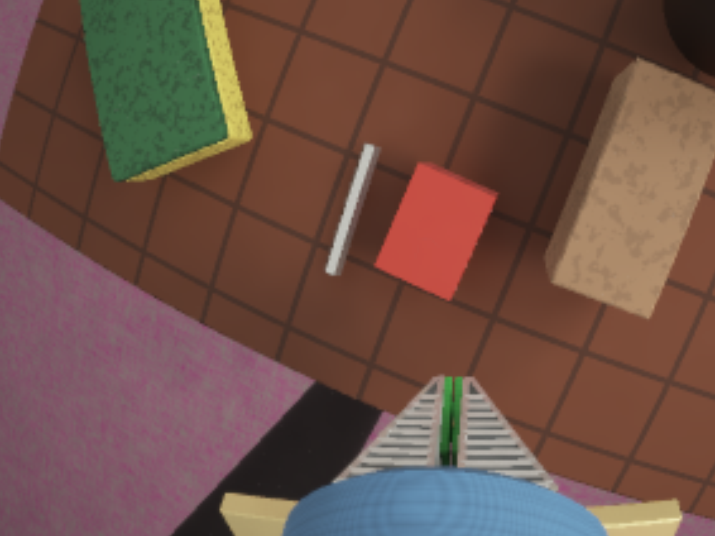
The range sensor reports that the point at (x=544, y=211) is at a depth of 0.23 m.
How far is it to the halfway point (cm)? 11.5
